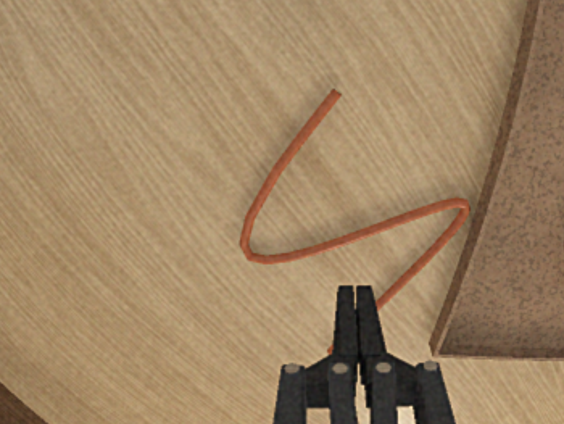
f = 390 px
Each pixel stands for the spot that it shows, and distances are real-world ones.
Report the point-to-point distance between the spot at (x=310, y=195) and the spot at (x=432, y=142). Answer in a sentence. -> As the crow flies, the spot at (x=310, y=195) to the spot at (x=432, y=142) is 6.9 cm.
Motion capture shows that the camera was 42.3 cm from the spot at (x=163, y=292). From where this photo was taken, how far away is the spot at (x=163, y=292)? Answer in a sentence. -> The spot at (x=163, y=292) is at a depth of 42.3 cm.
